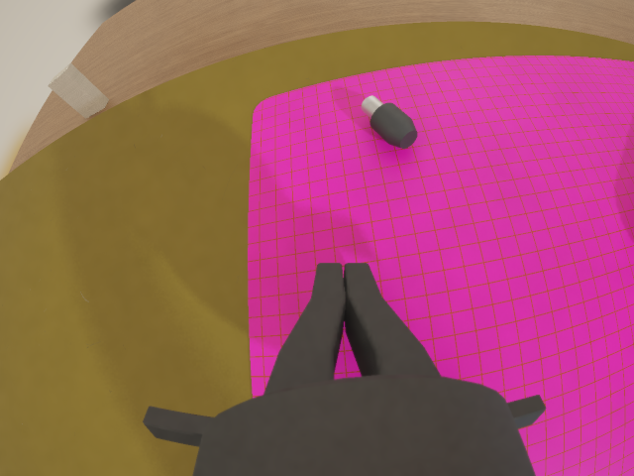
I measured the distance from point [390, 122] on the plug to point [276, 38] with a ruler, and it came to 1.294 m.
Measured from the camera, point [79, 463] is 0.103 m away.
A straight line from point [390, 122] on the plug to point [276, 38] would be 1.294 m long.
